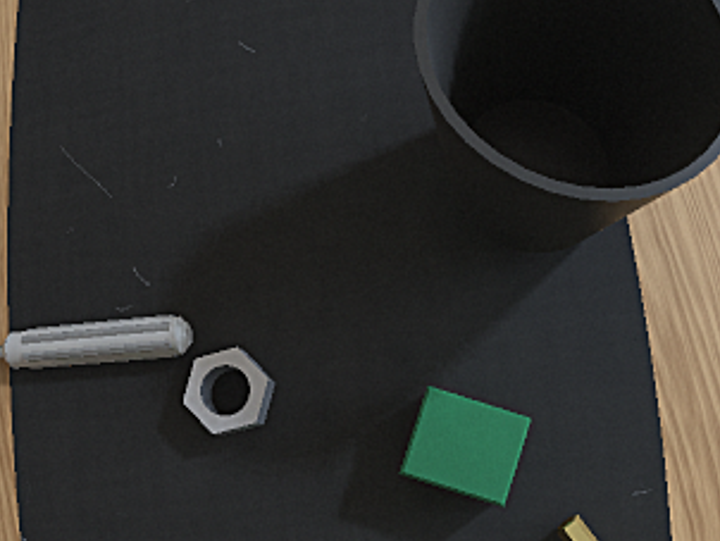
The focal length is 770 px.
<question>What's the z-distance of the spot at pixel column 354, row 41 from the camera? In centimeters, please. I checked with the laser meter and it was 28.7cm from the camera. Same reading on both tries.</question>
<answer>28.7cm</answer>
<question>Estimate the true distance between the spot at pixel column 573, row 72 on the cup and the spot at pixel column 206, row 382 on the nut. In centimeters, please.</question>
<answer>about 16.3cm</answer>
